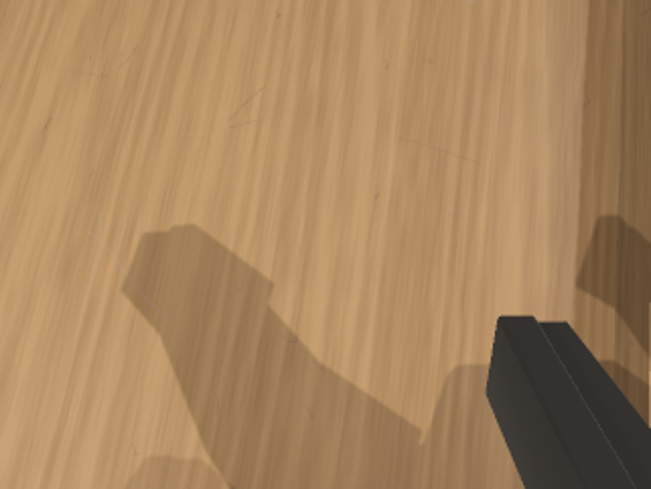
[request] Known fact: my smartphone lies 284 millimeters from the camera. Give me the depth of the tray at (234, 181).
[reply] 171 millimeters.
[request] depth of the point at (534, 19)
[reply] 191 millimeters.
